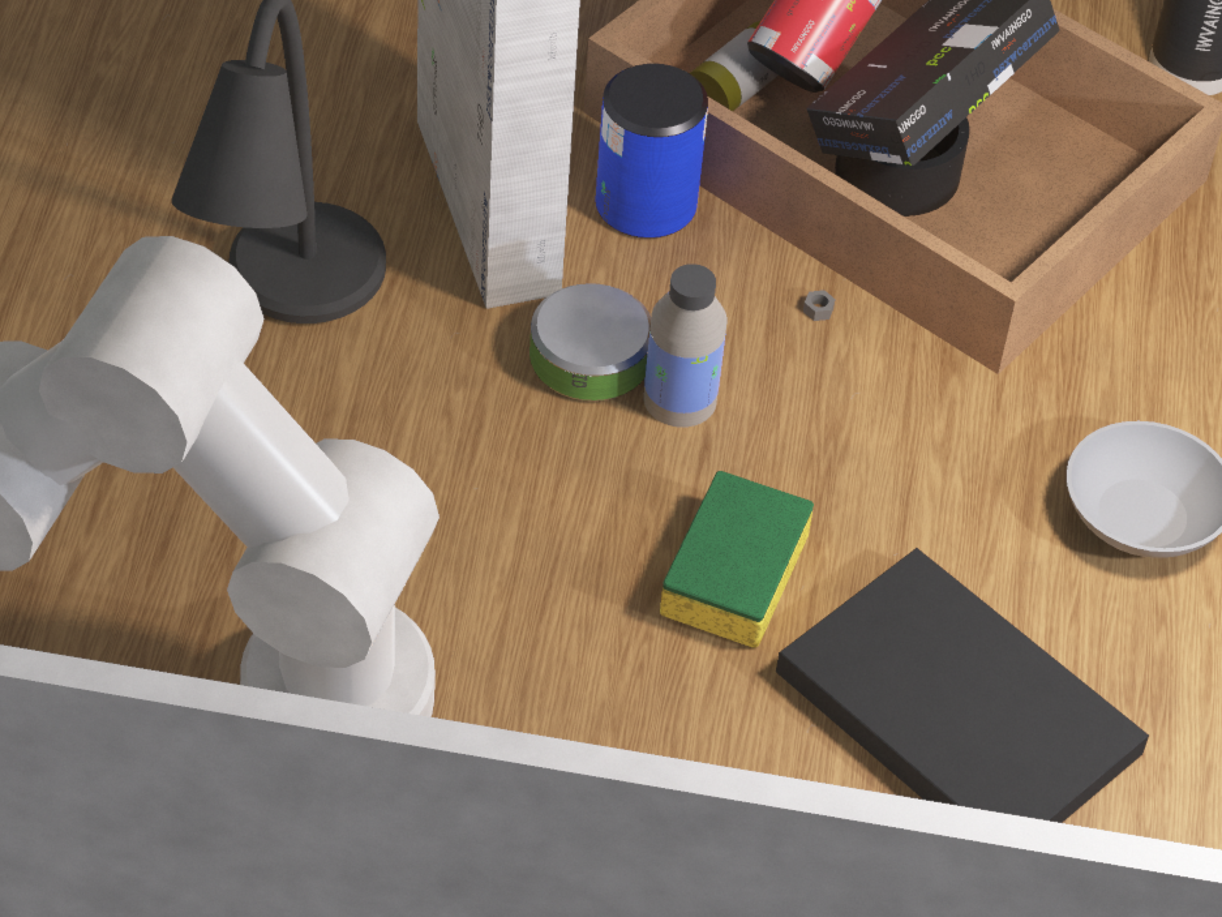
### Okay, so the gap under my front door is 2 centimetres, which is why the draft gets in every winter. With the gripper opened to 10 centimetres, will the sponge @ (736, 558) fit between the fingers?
Yep.

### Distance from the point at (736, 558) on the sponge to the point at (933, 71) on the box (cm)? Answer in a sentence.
The straight-line distance between the point at (933, 71) on the box and the point at (736, 558) on the sponge is 41 centimetres.

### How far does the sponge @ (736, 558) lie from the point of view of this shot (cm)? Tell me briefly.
Measured from the camera, the sponge @ (736, 558) is 186 centimetres away.

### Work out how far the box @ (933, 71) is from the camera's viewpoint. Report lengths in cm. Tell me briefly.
The depth of the box @ (933, 71) is 204 centimetres.

